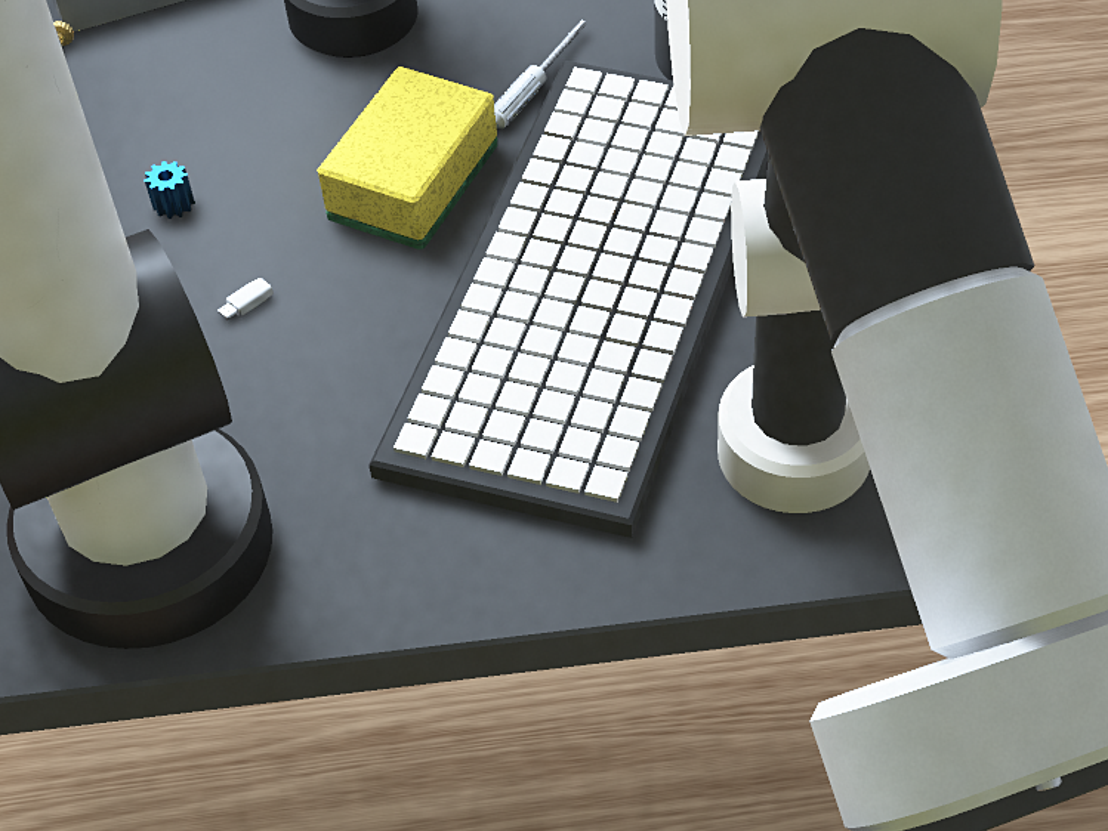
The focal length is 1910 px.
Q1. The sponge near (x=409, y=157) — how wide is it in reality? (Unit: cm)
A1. 6.7

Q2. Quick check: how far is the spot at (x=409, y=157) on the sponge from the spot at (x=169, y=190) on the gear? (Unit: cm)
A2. 12.9

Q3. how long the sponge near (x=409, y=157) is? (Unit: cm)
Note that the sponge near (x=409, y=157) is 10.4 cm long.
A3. 10.4

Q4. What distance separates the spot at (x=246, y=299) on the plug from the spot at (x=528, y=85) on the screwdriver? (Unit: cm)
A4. 22.6

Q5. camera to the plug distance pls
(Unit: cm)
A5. 104.5

